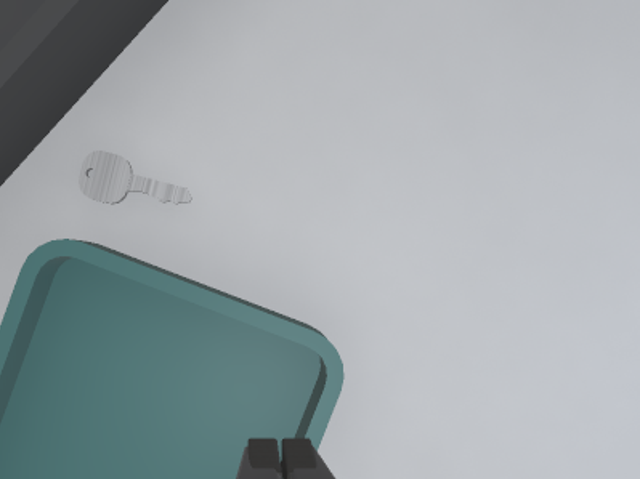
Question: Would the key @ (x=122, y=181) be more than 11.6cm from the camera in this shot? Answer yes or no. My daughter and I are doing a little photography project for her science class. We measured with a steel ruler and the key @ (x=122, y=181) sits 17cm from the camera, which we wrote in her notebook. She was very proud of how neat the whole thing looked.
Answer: Yes.

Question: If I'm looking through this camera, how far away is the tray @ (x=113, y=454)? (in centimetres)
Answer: 16.7cm.

